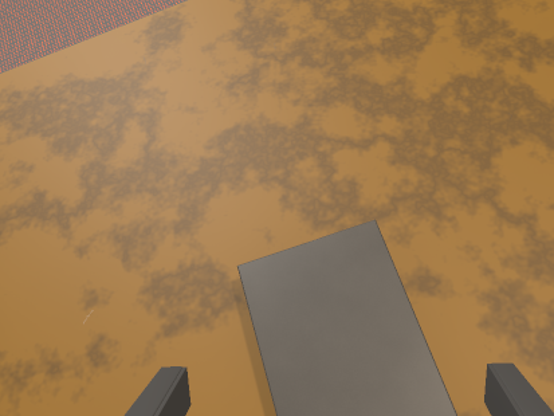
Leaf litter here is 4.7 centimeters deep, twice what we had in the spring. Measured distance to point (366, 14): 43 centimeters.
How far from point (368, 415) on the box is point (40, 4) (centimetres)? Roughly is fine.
I get 199 centimeters.
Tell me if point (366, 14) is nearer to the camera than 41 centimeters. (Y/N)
N
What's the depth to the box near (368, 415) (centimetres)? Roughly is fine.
25 centimeters from the camera.
